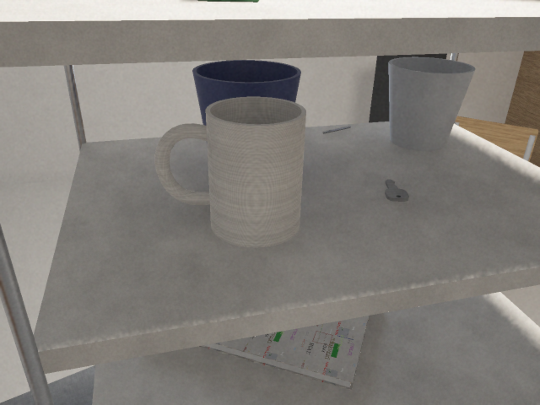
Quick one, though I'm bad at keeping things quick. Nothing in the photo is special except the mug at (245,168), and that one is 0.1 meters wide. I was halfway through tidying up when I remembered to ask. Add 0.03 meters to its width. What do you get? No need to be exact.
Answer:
0.13 meters.
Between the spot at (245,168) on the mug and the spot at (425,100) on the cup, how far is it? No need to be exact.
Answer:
0.24 meters.
